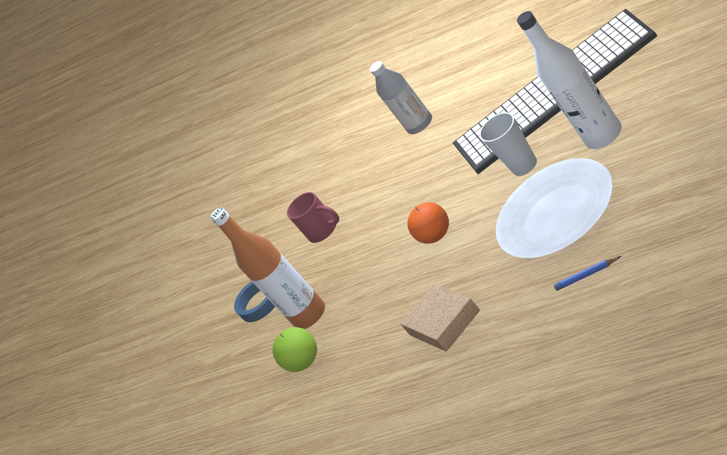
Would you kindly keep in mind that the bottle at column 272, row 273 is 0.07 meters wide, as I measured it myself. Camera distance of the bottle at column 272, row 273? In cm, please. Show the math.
Physical span ≈ 7.0 cm (from the question)
Endpoints: (250, 279), (279, 253)
Apparent span = sqrt((279 - 250)^2 + (279 - 253)^2) = 39 px
Focal length ≈ 1530 px
Distance from the camera = focal length * physical span / apparent span = 1530 * 7.0 / 39 = 274.6 cm
